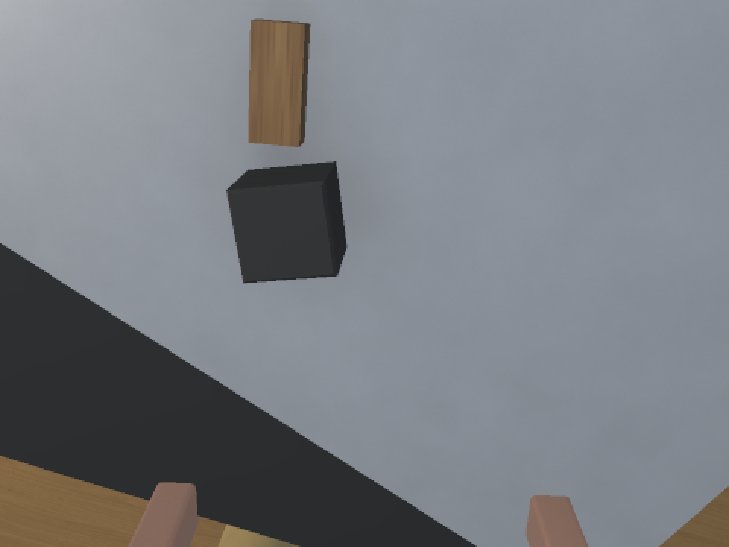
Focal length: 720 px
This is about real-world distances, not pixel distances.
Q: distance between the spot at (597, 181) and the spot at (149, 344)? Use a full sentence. Measured point to point, the spot at (597, 181) and the spot at (149, 344) are 22.9 centimeters apart.
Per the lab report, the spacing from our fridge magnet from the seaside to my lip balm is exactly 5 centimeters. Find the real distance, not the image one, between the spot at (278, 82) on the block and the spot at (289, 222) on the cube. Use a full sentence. A straight line from the spot at (278, 82) on the block to the spot at (289, 222) on the cube would be 5.9 centimeters long.
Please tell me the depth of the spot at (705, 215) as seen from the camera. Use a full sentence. The distance between the lens and the spot at (705, 215) is 31.5 centimeters.
